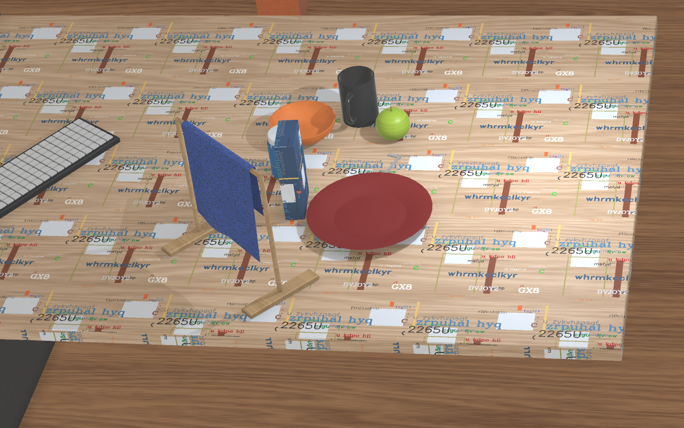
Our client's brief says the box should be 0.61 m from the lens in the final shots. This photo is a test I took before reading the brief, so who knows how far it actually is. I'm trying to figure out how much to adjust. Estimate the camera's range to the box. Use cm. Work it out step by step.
Physical size ~ 19.8 cm
Opposite edges: (284, 120), (299, 219)
Size in pixels = sqrt((299 - 284)**2 + (219 - 120)**2) = 100 px
Focal length ~ 2050 px
Depth = focal length * physical size / size in pixels = 2050 * 19.8 / 100 = 405.9 cm
